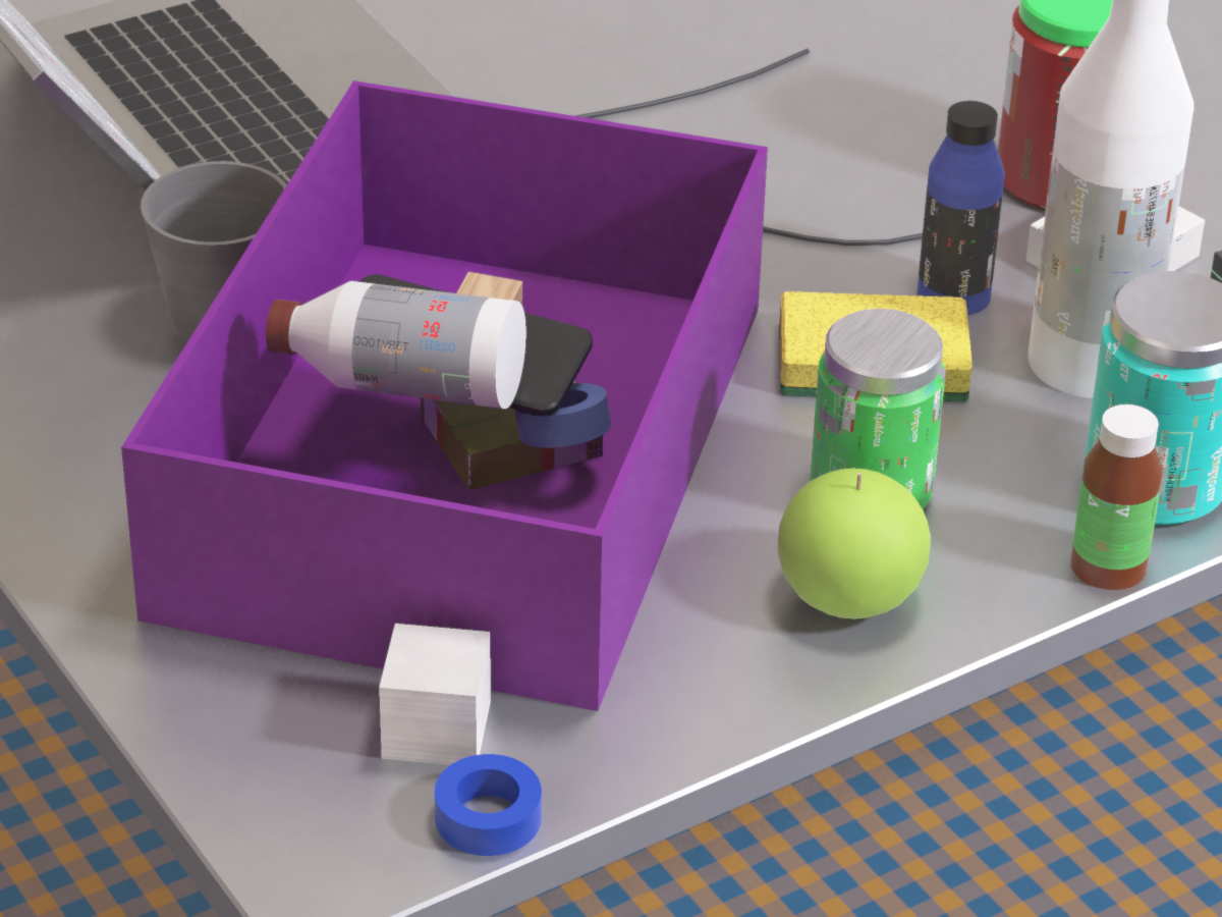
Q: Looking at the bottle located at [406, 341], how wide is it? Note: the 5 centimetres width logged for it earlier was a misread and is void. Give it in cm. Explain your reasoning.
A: Distance ≈ 177.0 cm
Opposite edges: (388, 393), (401, 288)
Apparent span = √((401 - 388)² + (393 - 288)²) = 106 px
Focal length ≈ 3220 px
True span = distance × apparent span / focal length = 177.0 × 106 / 3220 = 5.8 cm
